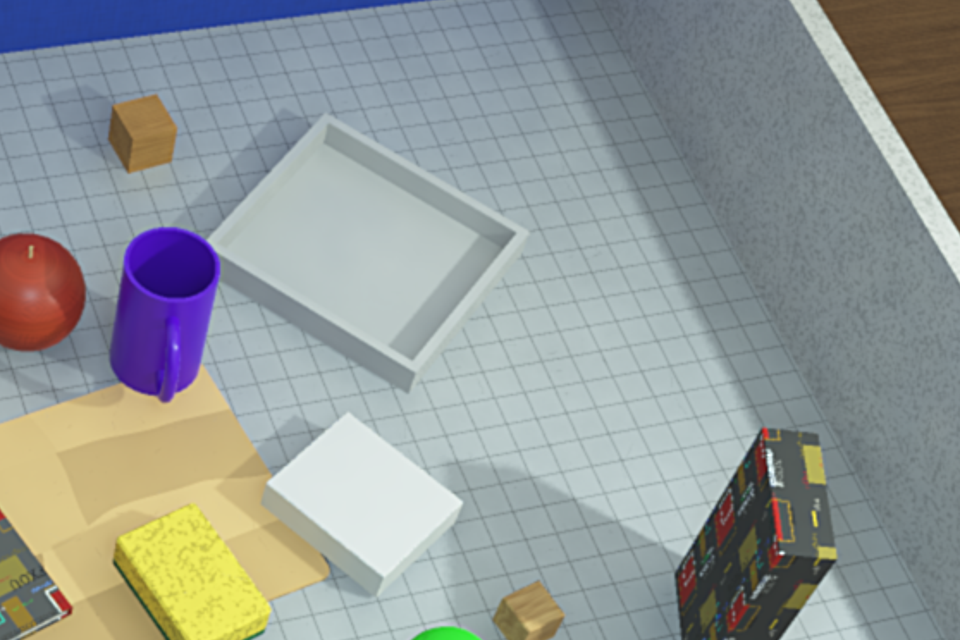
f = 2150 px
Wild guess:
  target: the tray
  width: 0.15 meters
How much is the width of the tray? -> About 0.19 meters across.
